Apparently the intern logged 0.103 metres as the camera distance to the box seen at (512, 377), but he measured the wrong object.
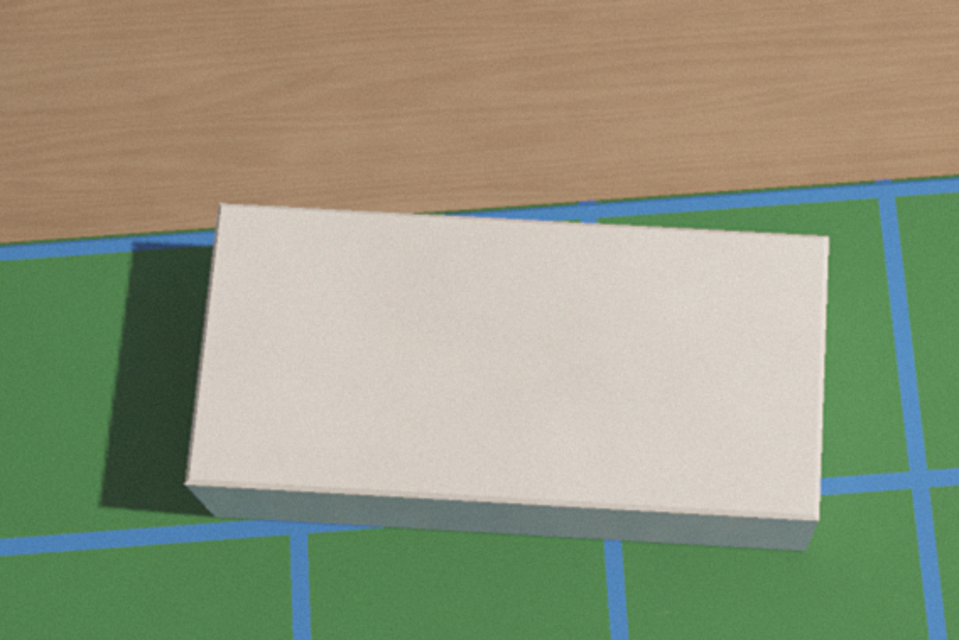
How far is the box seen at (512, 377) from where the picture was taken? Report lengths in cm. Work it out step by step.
True span: about 5.5 cm
Endpoints: (500, 532), (517, 220)
Span in pixels = sqrt((517 - 500)^2 + (532 - 220)^2) = 312 px
Focal length: about 2020 px
Depth = focal length * true span / span in pixels = 2020 * 5.5 / 312 = 35.6 cm
